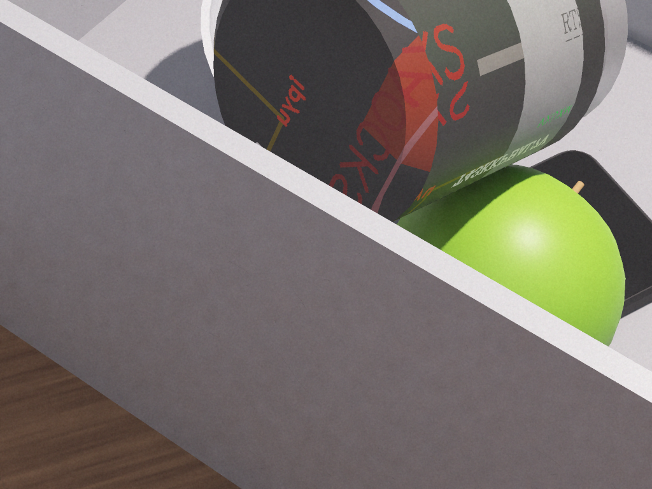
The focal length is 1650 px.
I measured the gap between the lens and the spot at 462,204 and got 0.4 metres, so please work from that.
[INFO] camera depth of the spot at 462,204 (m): 0.4
